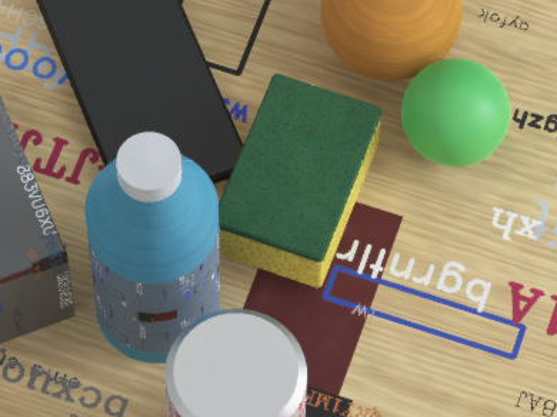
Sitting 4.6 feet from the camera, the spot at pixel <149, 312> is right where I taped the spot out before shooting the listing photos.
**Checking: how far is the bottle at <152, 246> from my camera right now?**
4.4 feet

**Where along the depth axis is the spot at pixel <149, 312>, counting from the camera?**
4.6 feet

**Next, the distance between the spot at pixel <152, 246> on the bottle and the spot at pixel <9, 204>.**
0.3 feet

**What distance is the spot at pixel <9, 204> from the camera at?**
4.6 feet

